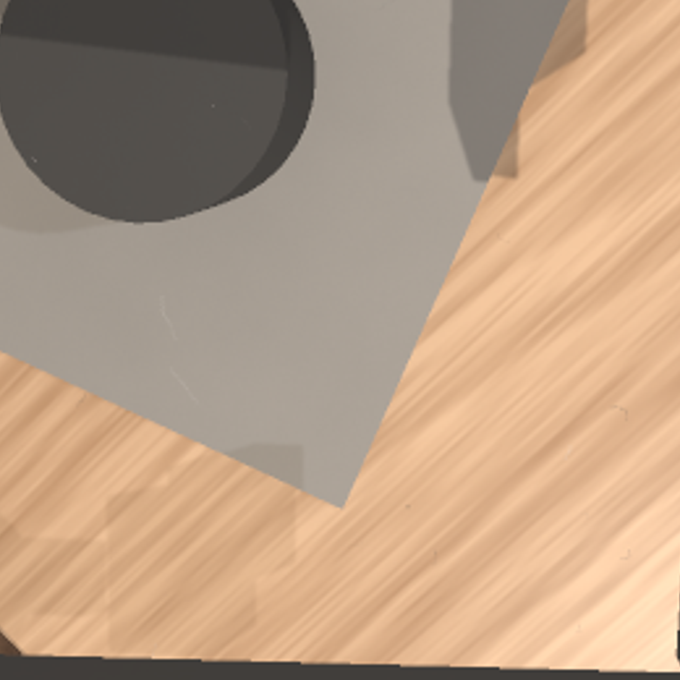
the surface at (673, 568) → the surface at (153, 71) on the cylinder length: 13.4cm
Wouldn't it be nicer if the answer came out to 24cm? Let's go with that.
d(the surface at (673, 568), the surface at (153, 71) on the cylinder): 13.4cm
